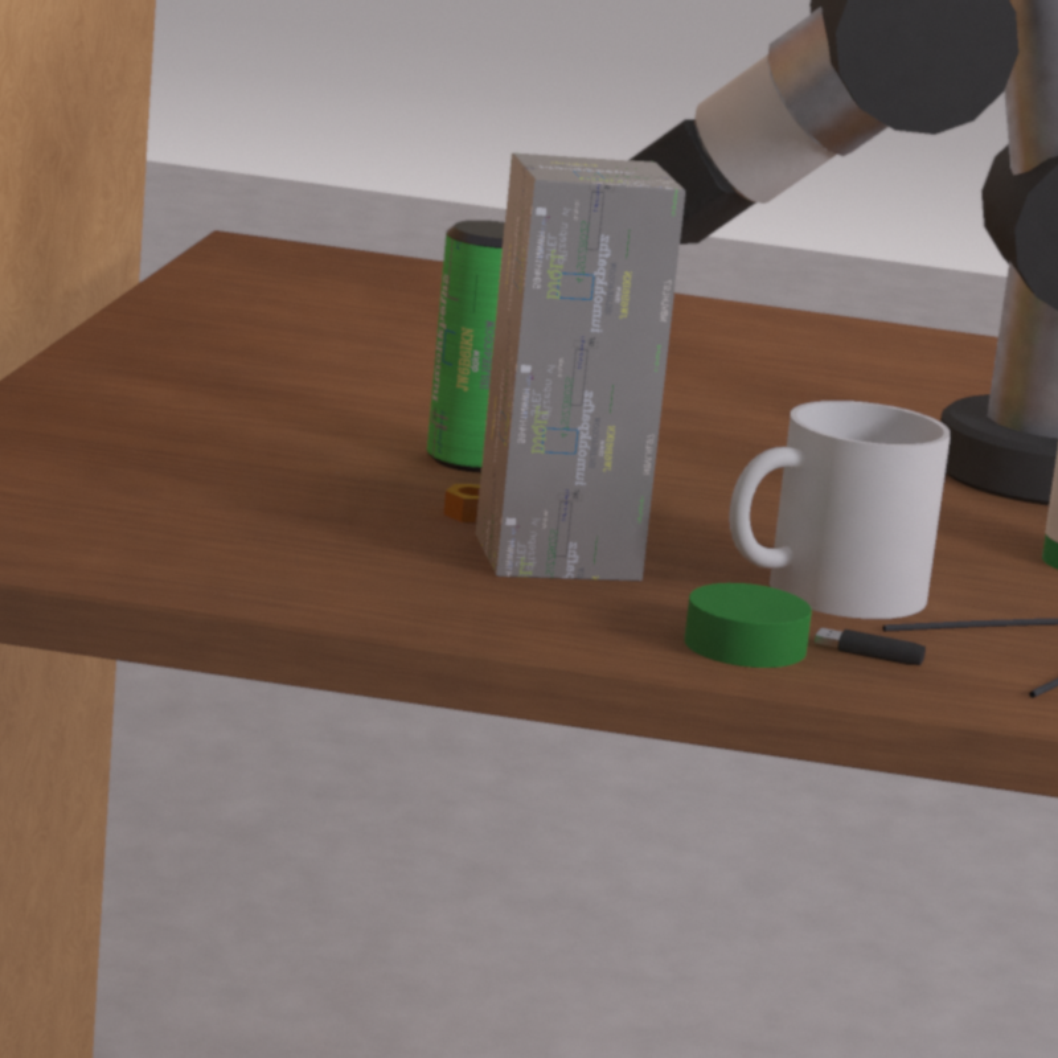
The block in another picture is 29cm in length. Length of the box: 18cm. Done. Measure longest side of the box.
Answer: 18cm
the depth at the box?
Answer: approx. 131cm
